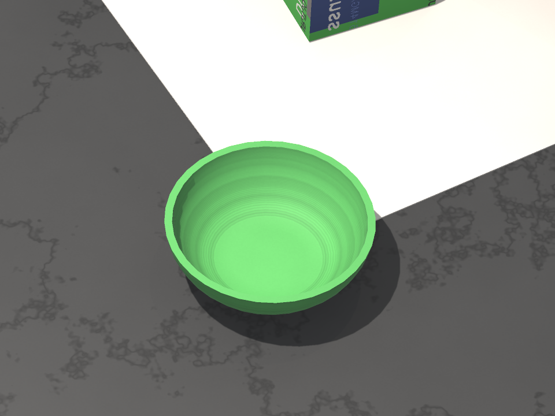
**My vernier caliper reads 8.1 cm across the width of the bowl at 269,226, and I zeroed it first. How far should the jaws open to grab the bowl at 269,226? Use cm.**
8.1 cm.

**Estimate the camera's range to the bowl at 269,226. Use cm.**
96.9 cm.

